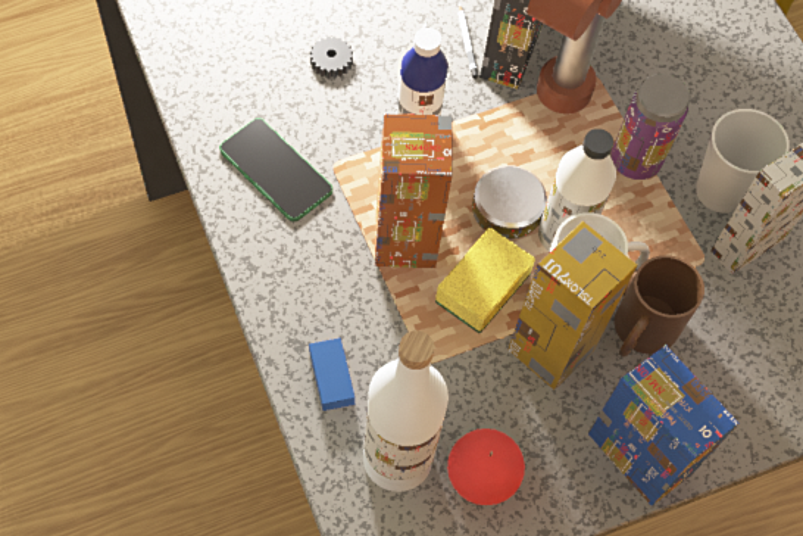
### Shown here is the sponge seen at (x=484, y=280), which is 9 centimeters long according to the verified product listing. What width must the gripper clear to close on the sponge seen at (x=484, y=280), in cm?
6.1 centimeters

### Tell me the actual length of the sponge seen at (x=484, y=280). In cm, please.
9 centimeters

